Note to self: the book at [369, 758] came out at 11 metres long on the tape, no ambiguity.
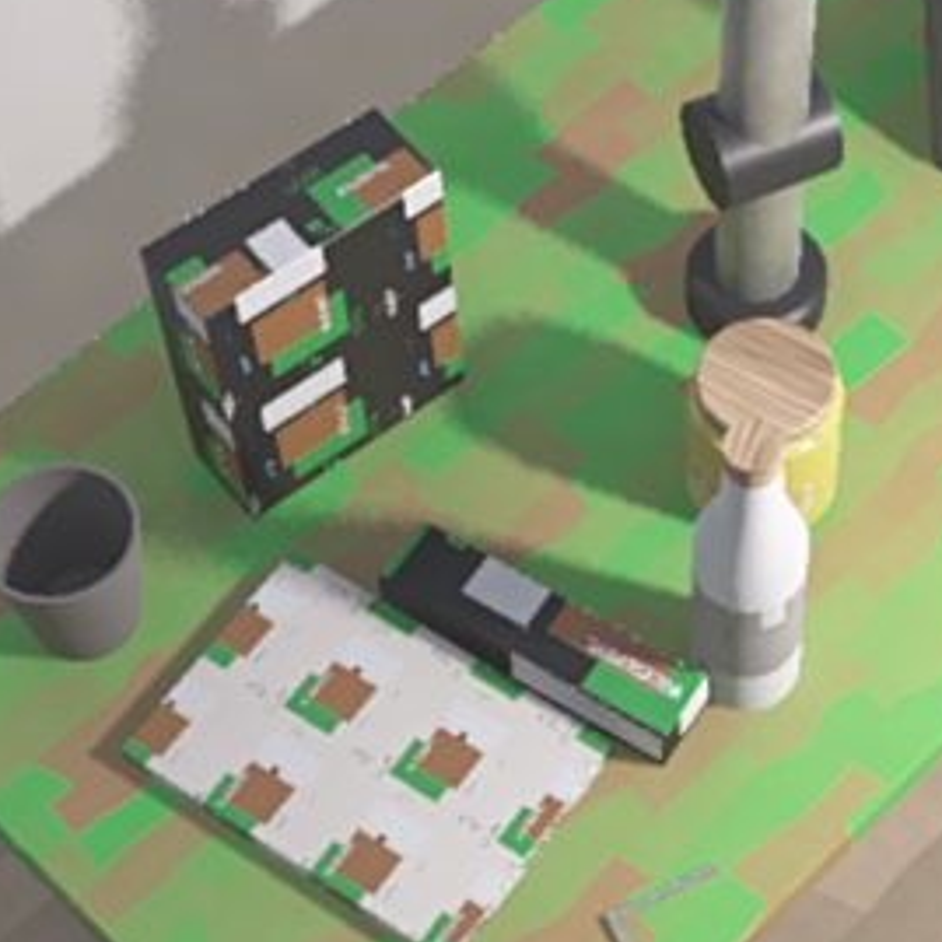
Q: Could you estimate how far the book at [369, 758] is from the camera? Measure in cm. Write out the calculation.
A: 11 metres can't be right, so I'll go by the picture.
Actual span ≈ 21.6 cm
Opposite edges: (209, 648), (529, 856)
Span in the image = sqrt((529 - 209)^2 + (856 - 648)^2) = 382 px
Focal length ≈ 2780 px
Depth = focal length * actual span / span in the image = 2780 * 21.6 / 382 = 157.2 cm
